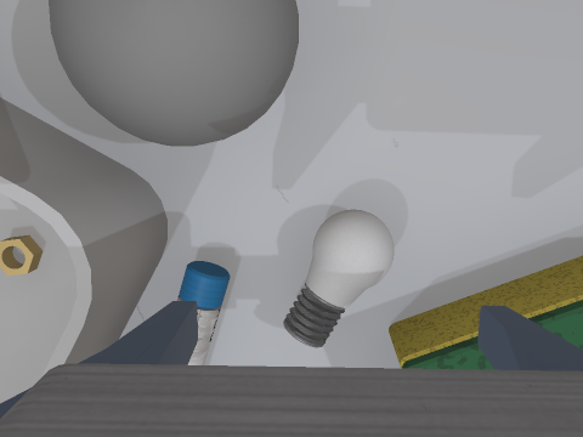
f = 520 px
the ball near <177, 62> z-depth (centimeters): 11.8
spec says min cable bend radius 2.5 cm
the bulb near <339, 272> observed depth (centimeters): 16.4
